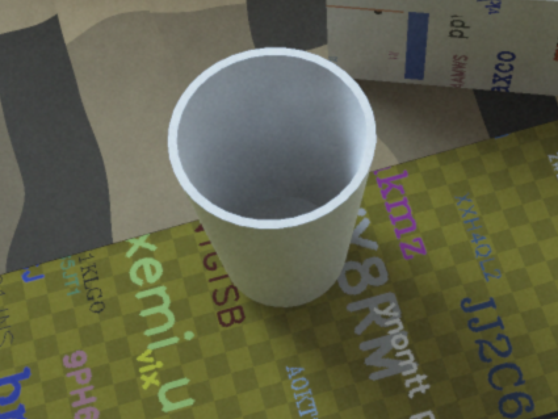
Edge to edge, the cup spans 2.7 inches.
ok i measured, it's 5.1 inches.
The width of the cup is 5.1 inches.
